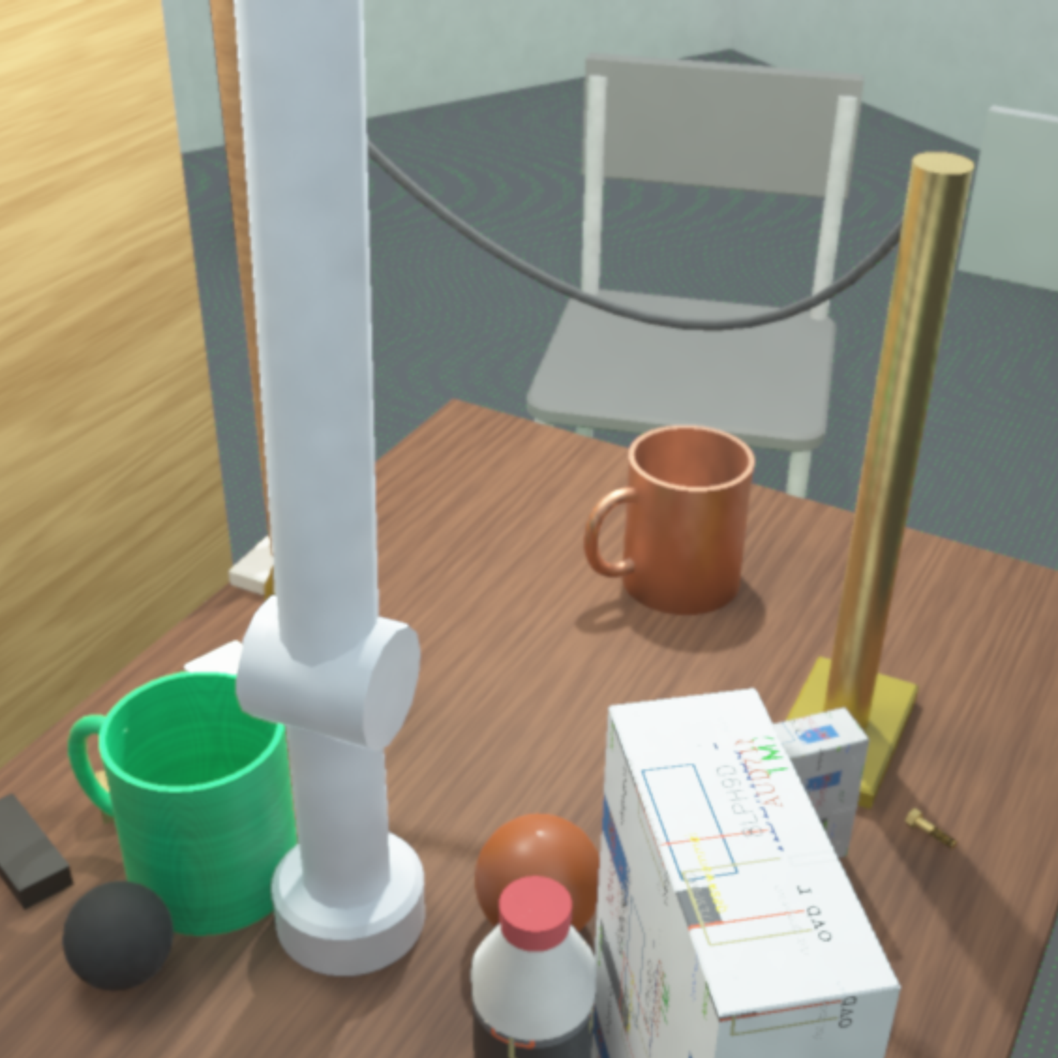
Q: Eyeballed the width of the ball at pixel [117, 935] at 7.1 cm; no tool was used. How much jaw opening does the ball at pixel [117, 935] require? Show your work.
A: Depth ~ 72.9 cm
Opposite edges: (62, 936), (171, 936)
Apparent span = 171 - 62 = 109 px
Focal length ~ 1490 px
Real span = depth * apparent span / focal length = 72.9 * 109 / 1490 = 5.3 cm
